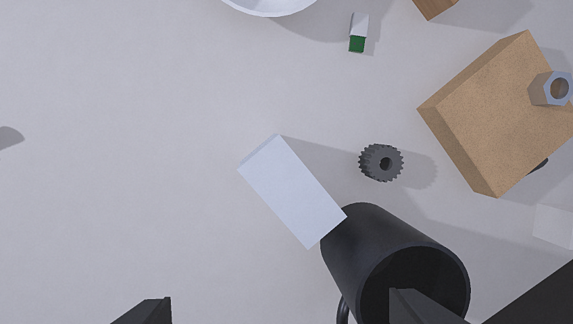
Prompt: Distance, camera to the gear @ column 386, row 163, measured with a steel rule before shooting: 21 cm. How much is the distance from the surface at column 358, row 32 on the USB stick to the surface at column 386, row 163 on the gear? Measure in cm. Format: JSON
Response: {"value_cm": 9.8}

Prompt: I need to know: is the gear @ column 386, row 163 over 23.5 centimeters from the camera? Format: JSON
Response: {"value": false}

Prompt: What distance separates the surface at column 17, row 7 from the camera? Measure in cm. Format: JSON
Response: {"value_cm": 18}

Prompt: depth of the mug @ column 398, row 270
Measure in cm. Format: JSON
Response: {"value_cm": 21.5}

